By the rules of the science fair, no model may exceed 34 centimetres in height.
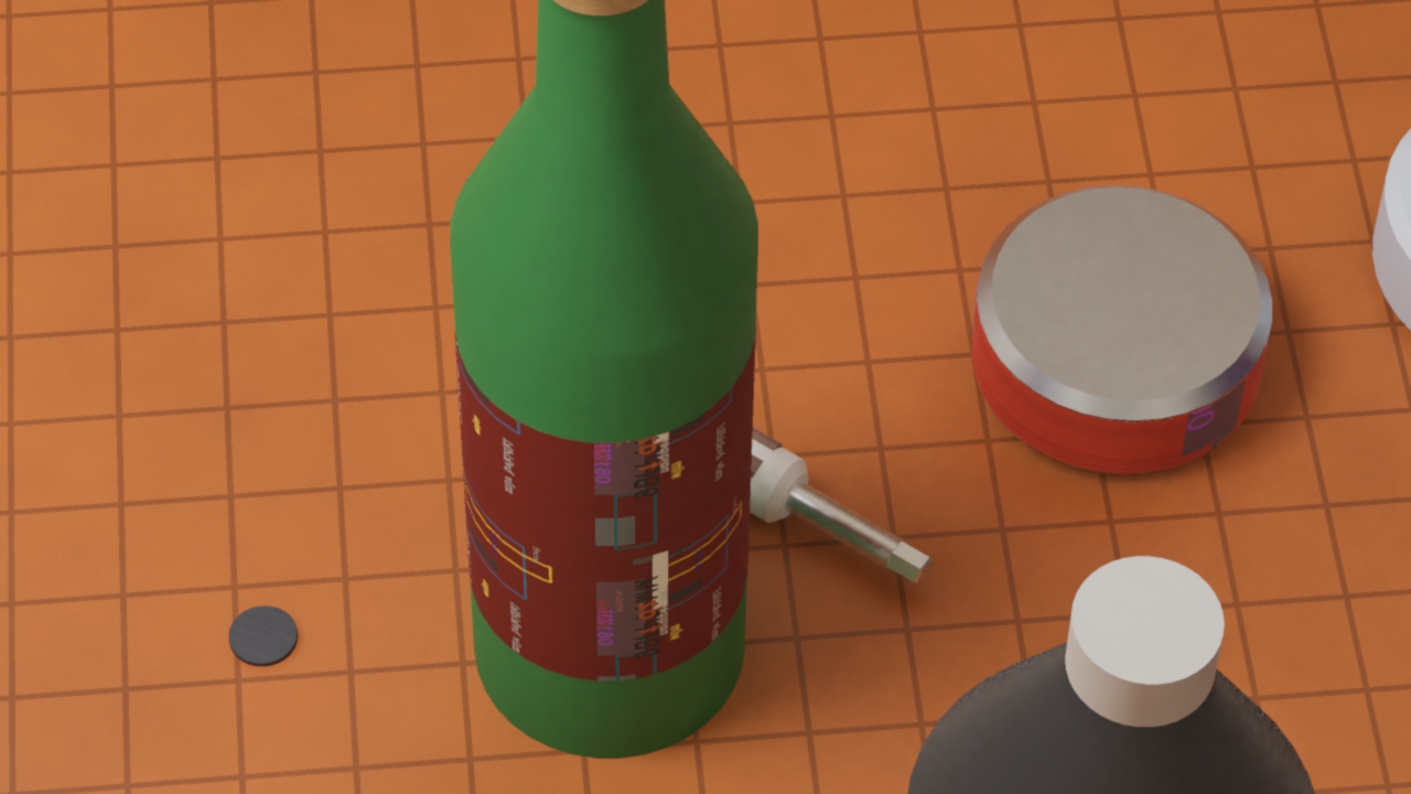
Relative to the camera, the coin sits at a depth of 122 centimetres.
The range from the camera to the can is 125 centimetres.
